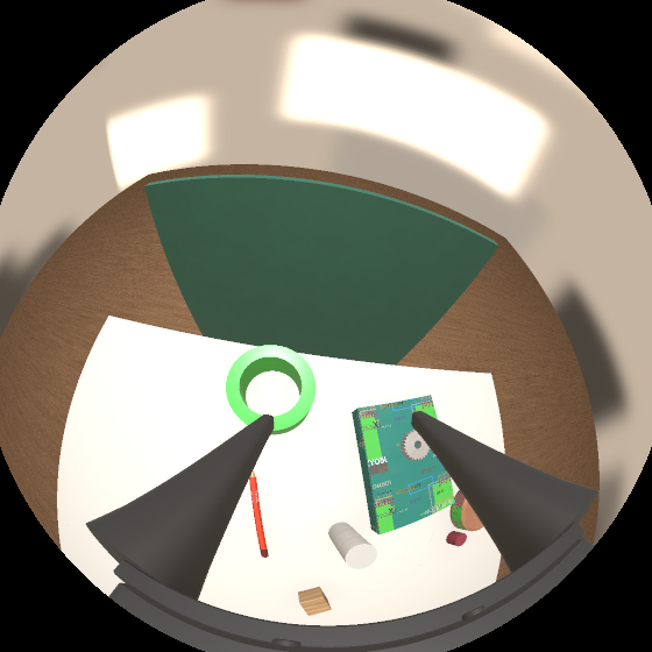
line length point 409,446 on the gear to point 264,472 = 19 cm
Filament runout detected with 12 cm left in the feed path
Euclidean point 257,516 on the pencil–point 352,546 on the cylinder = 12 cm
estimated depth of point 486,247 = 39 cm
